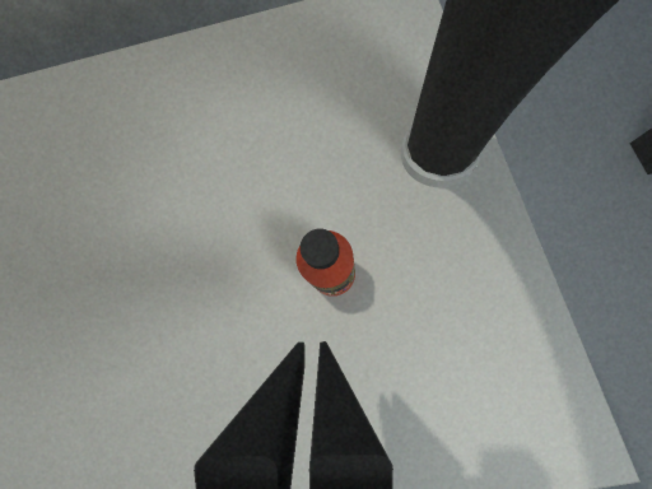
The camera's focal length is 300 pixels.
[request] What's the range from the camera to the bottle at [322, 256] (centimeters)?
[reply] 22.7
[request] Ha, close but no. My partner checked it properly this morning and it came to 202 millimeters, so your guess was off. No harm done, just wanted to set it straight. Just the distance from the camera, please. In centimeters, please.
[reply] 20.2
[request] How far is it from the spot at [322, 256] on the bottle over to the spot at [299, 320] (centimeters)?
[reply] 11.5
